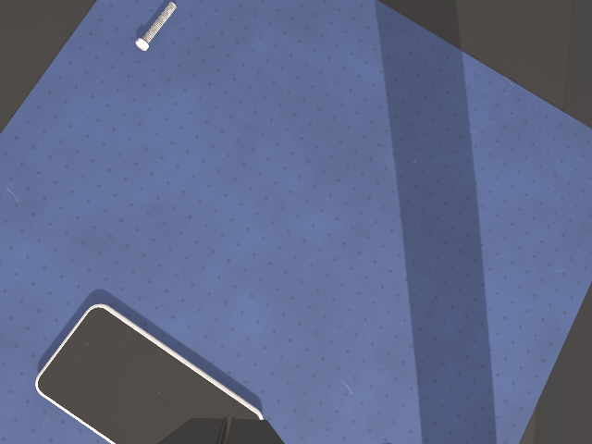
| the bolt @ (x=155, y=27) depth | 14.9 inches |
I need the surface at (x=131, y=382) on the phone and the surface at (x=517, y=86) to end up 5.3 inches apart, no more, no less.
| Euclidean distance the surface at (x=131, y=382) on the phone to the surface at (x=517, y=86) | 14.8 inches |
